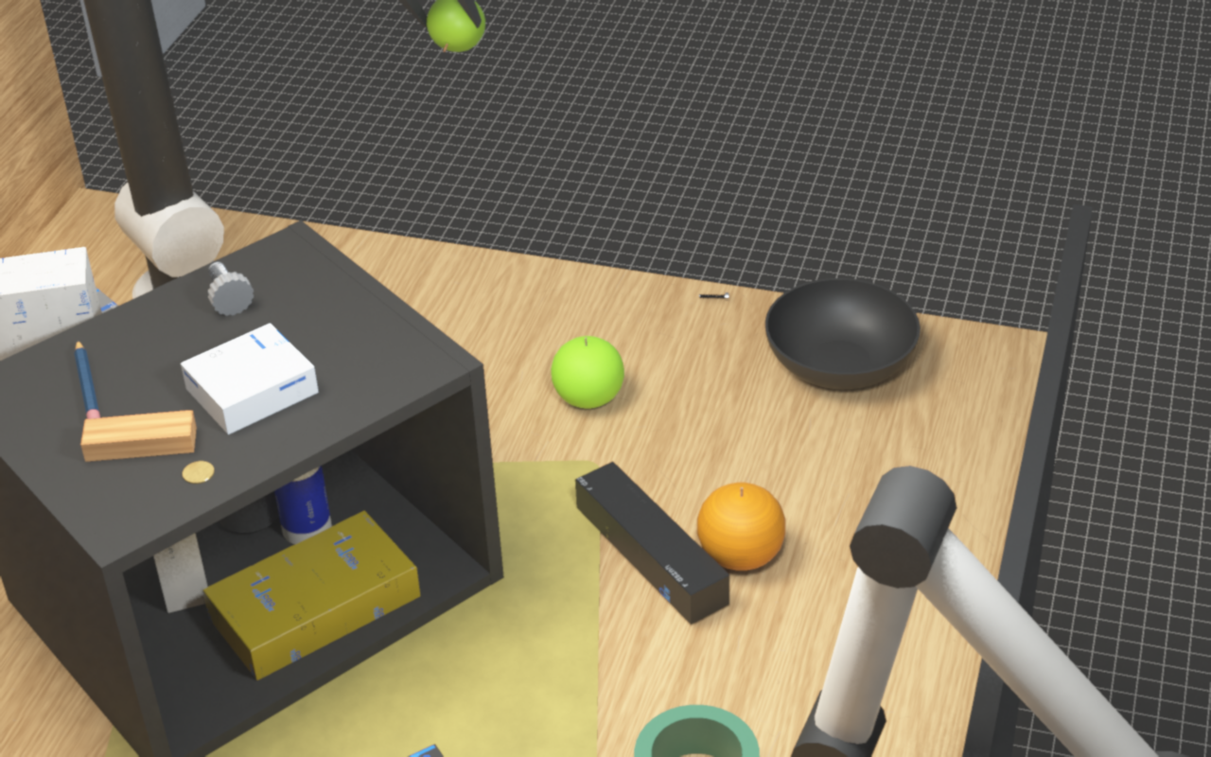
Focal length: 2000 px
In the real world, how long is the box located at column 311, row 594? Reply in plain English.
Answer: I make the box located at column 311, row 594 about 18cm.
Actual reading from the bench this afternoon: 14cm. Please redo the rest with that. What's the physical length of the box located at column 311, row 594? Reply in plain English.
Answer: 14cm.
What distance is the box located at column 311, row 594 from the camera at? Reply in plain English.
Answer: 143cm.
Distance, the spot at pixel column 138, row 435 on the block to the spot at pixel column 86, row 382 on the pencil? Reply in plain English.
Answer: I get 8cm.
